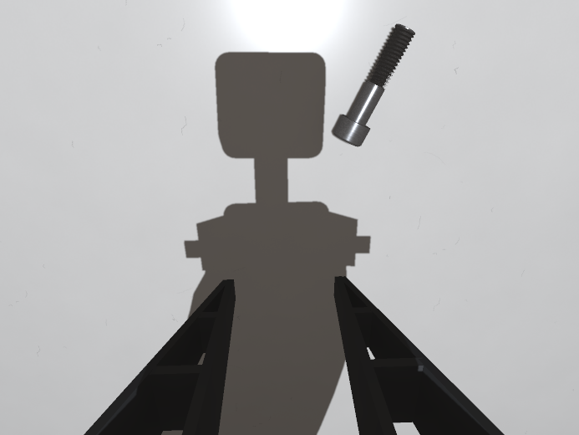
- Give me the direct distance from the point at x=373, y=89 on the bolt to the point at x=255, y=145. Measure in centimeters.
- 6.4 cm
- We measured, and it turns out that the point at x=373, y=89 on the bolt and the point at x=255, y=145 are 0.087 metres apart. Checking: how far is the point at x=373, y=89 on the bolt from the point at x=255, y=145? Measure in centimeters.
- 8.7 cm
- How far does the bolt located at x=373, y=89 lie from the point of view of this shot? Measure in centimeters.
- 23 cm
